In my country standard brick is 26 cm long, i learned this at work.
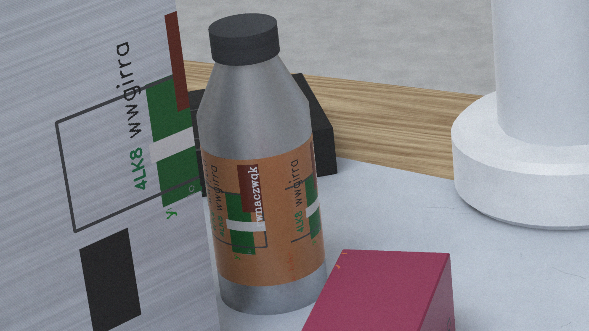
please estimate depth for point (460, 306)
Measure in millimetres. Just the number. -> 763
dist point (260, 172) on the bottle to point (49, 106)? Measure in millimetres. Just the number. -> 127
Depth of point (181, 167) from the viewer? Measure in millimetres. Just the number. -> 698
